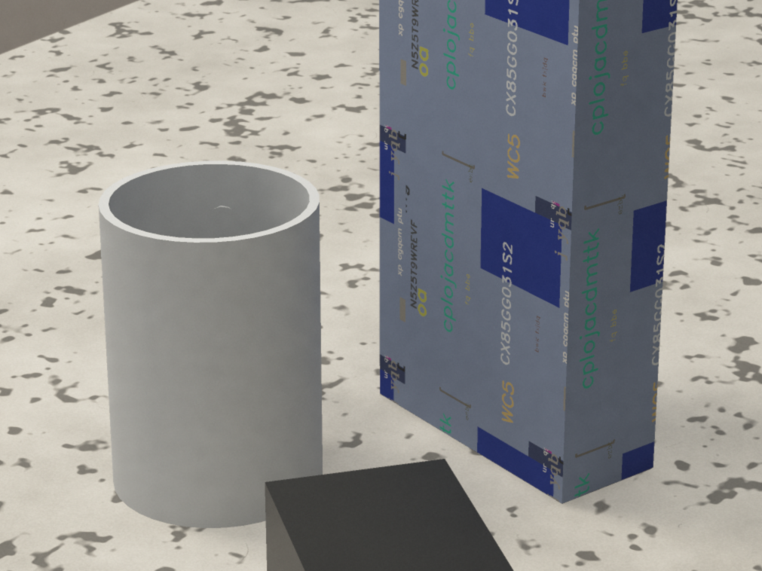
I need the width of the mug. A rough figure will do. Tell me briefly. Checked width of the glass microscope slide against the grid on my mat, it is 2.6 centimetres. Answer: Around 7 centimetres, I'd say.
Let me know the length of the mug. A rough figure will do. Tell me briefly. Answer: About 12 centimetres, I think.
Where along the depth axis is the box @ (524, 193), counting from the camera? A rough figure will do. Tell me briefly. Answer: Depth: 68 centimetres.
